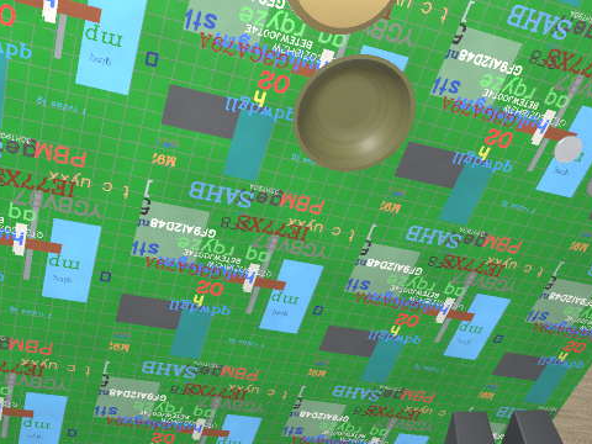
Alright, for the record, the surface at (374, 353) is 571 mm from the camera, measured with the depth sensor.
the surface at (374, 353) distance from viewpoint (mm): 571
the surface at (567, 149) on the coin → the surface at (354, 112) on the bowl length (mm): 169
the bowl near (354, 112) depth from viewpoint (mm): 444
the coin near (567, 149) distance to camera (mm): 490
